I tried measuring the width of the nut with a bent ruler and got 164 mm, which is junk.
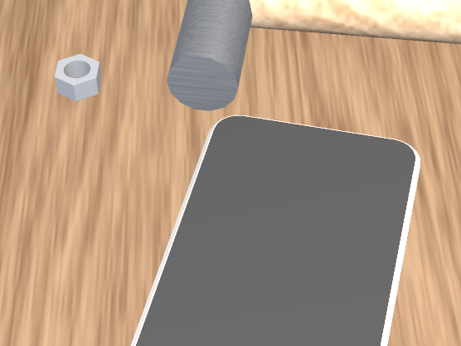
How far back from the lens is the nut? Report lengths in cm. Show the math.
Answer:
Physical size ~ 1.8 cm
Opposite edges: (55, 80), (101, 74)
Apparent size = sqrt((101 - 55)**2 + (80 - 74)**2) = 46 px
Focal length ~ 1140 px
Depth = focal length * physical size / apparent size = 1140 * 1.8 / 46 = 44.6 cm
